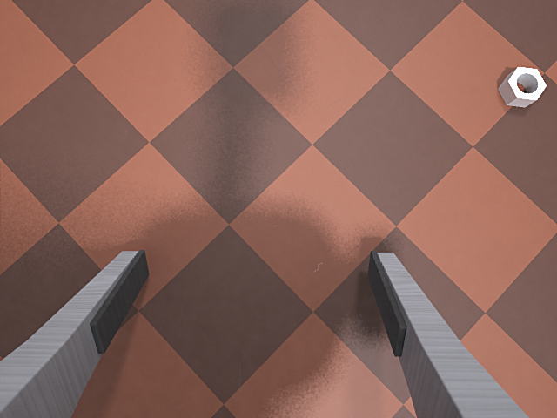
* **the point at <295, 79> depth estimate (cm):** 14.7
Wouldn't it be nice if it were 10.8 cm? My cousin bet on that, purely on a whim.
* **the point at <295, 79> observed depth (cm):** 14.7
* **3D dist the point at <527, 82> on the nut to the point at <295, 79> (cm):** 9.2
